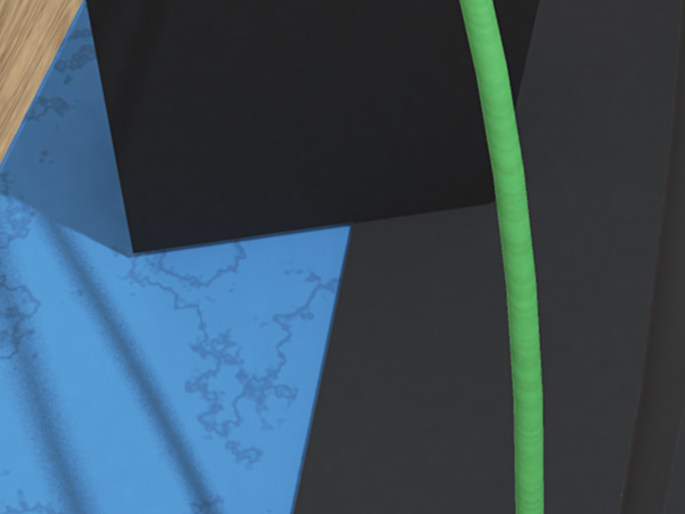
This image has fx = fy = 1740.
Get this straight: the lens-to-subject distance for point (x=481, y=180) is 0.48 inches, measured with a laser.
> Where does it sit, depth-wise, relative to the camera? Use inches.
I think there's been a mix-up: it looks like 17.9 inches, not 0.48 inches.
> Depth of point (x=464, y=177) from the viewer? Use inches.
approximately 17.7 inches
